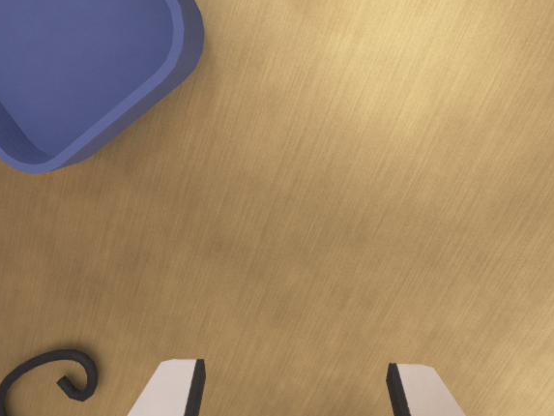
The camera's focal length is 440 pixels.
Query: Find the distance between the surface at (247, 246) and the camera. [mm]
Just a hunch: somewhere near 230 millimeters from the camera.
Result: 177 millimeters or so.
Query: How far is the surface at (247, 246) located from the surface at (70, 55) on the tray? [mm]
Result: Roughly 99 millimeters in a straight line.
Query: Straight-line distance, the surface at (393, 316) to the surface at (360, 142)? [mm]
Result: roughly 69 millimeters
